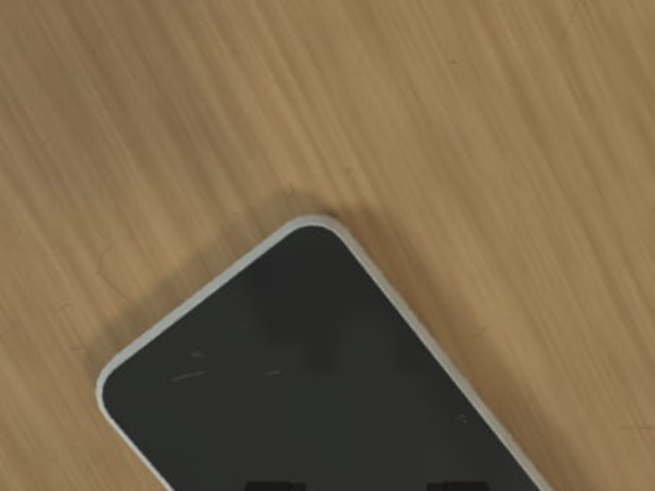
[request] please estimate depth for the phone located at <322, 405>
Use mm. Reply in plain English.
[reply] Seen from the camera, the phone located at <322, 405> lies at a depth of 170 mm.
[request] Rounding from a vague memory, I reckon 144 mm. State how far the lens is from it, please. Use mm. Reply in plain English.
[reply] The phone located at <322, 405> sits 170 mm from the camera.
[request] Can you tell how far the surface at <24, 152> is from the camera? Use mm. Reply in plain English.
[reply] The surface at <24, 152> has a depth from the camera of 172 mm.
